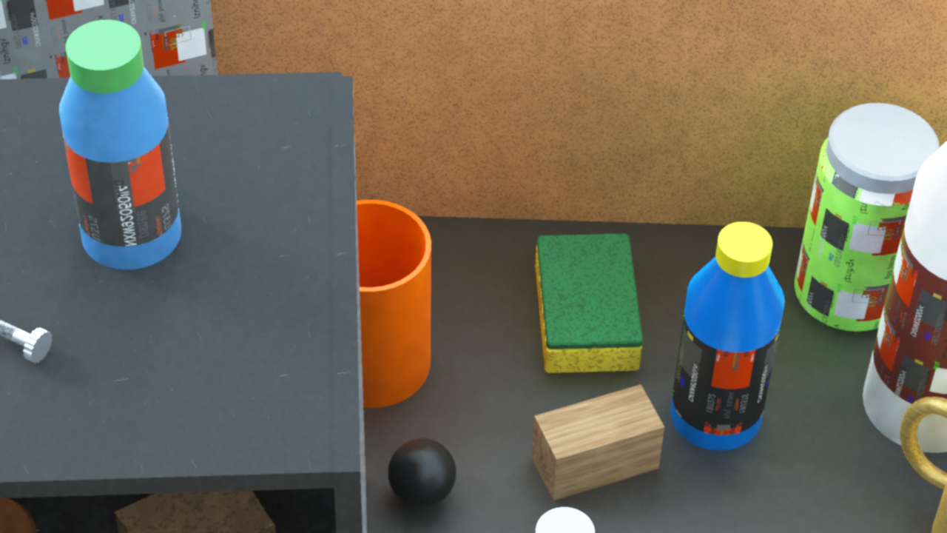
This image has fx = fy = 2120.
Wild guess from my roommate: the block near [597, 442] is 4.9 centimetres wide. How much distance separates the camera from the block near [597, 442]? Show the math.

Real span: about 5.2 cm
Opposite edges: (585, 401), (610, 483)
Apparent span = sqrt((610 - 585)^2 + (483 - 401)^2) = 86 px
Depth = focal length * real span / apparent span = 2120 * 5.2 / 86 = 128.2 cm
